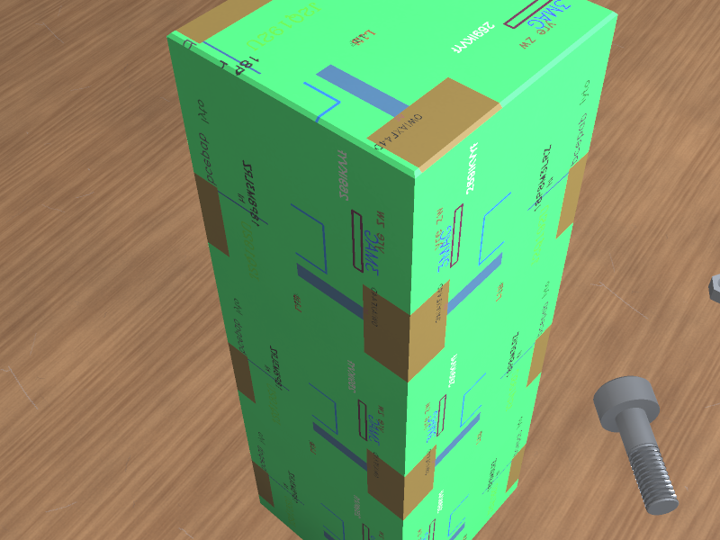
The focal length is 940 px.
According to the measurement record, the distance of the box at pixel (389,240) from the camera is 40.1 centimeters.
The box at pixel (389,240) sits 40.1 centimeters from the camera.
